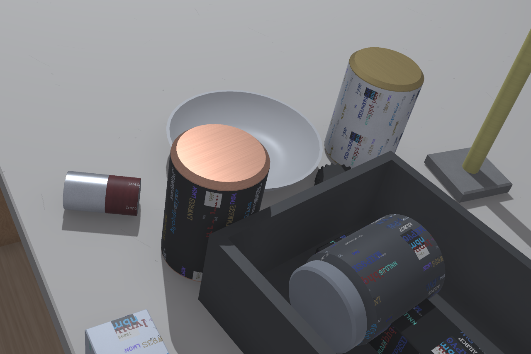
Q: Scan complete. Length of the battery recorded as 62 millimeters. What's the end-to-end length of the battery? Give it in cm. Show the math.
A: Actual size ≈ 6.2 cm (your figure)
There's nothing to calculate: the length is 6.2 cm.
